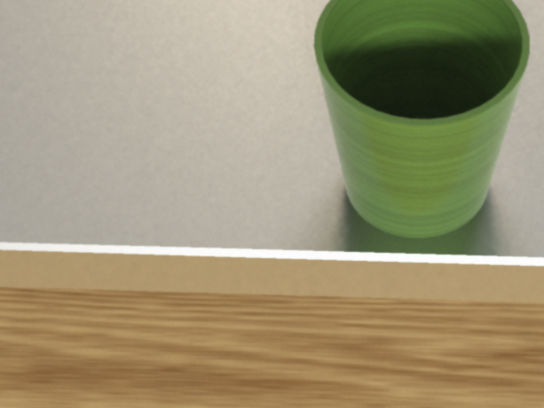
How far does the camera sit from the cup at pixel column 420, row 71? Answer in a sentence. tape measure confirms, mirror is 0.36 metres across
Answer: The cup at pixel column 420, row 71 sits about 1.192 metres away.
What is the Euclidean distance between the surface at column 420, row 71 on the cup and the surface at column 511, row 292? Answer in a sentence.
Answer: I get 0.099 metres.
